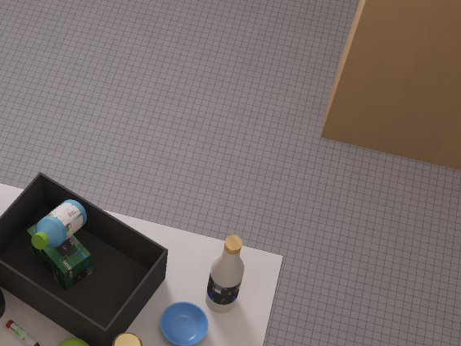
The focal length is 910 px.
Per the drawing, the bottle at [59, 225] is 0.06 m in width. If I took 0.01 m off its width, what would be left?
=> 0.05 m
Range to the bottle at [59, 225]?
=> roughly 1.8 m
